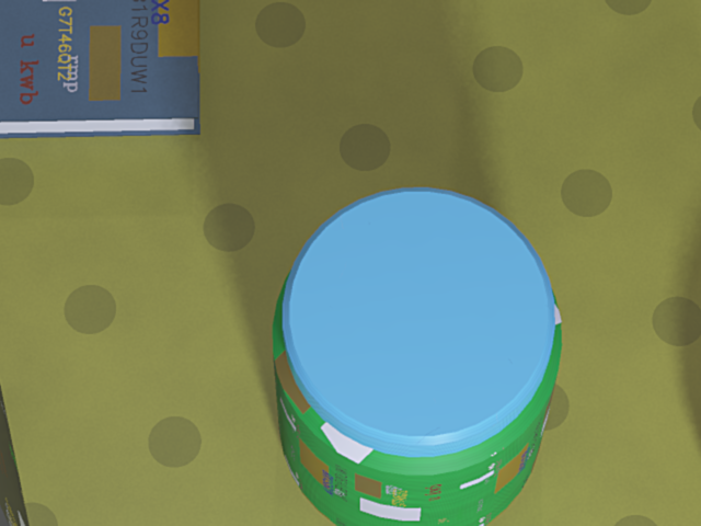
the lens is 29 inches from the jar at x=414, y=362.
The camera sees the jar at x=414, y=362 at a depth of 29 inches.
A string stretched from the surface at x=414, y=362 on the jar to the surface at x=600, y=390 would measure 5 inches.
